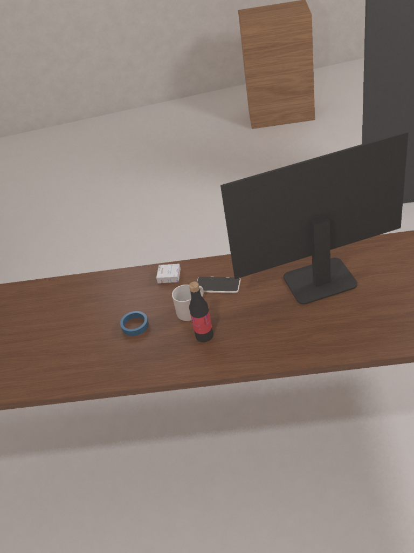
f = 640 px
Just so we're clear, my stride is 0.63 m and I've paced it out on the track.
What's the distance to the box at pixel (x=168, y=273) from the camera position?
Around 2.33 m.
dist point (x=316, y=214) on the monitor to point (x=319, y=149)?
Around 2.07 m.
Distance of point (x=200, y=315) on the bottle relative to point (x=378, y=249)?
Around 0.74 m.
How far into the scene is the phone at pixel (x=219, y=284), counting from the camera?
Around 2.28 m.
